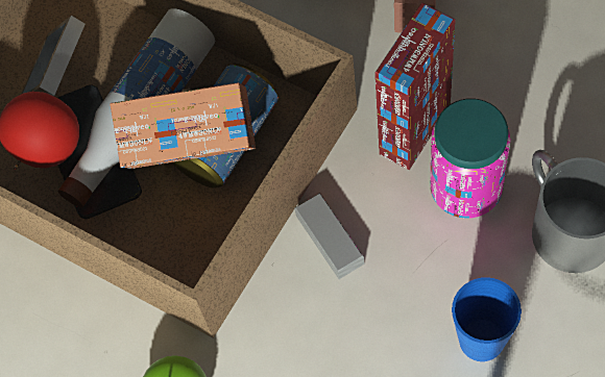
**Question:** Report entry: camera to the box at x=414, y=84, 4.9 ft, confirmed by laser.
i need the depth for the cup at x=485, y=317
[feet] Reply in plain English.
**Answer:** 5.2 ft from the camera.

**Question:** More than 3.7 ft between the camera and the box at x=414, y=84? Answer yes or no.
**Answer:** yes

